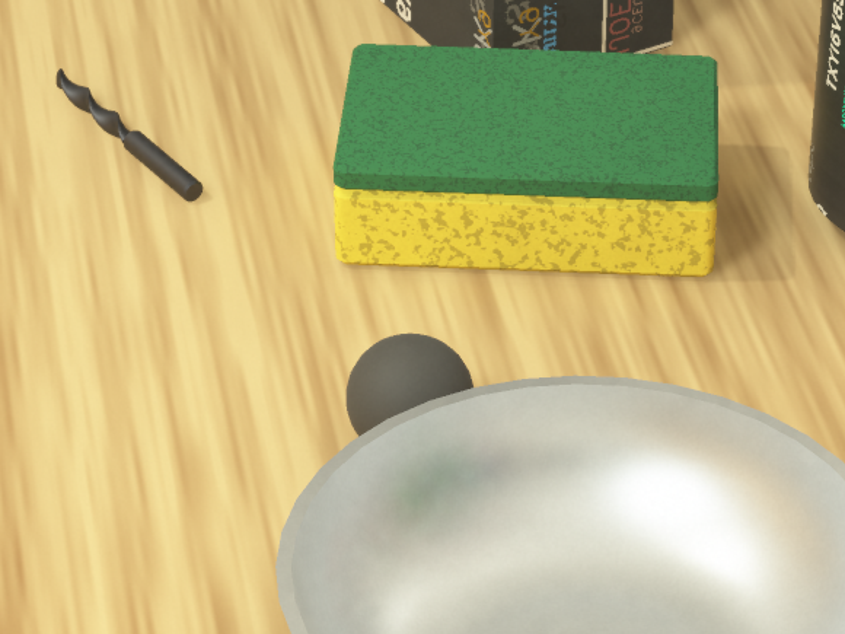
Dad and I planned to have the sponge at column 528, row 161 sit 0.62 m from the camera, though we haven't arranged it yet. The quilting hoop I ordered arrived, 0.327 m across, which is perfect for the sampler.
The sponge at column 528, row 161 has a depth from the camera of 0.745 m.
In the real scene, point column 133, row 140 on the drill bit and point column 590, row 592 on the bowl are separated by 0.202 m, point to point.
